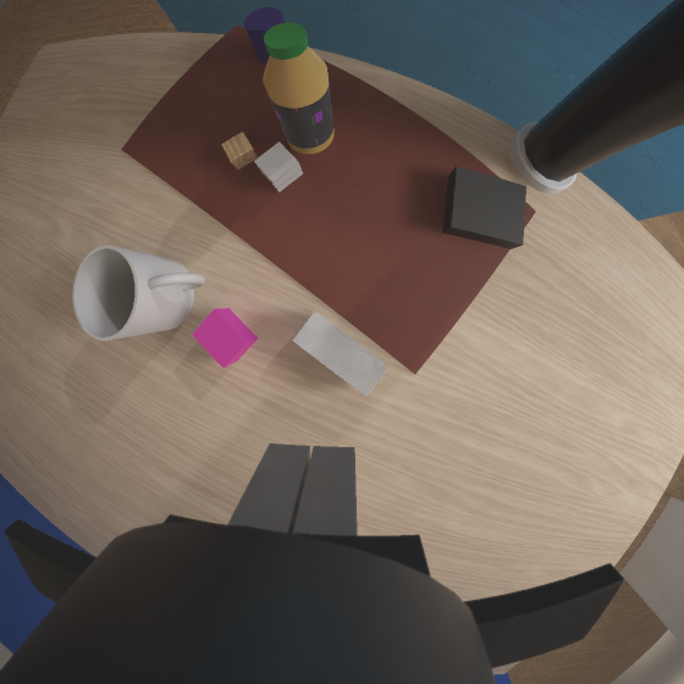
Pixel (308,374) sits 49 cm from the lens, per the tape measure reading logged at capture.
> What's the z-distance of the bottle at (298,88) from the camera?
28 cm
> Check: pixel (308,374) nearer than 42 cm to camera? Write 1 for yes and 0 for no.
0
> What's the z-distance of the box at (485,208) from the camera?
41 cm
